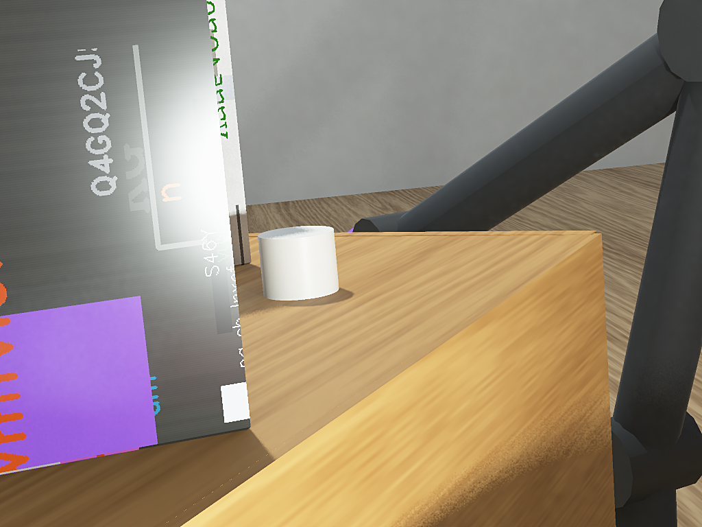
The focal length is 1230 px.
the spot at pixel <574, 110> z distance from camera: 766 mm
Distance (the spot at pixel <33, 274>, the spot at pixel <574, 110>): 535 mm
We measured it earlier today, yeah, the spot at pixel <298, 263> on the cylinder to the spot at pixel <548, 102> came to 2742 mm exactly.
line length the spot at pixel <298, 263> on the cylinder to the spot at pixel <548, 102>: 2742 mm
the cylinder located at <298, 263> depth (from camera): 420 mm
